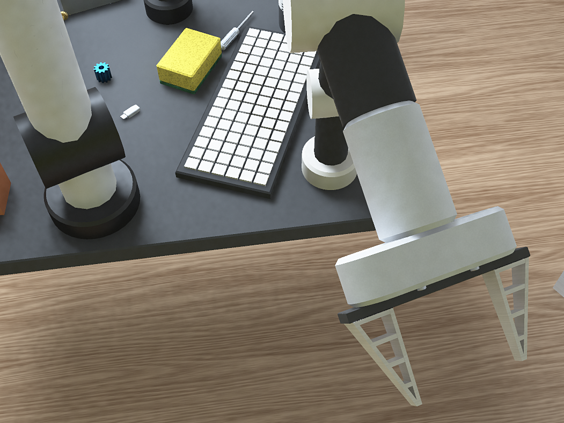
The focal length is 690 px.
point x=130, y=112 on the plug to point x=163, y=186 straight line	0.137 metres
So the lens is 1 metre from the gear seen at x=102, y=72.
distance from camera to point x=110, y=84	1.012 metres
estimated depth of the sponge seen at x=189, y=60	0.987 metres
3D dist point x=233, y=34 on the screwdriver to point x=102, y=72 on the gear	0.205 metres
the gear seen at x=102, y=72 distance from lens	1 metre
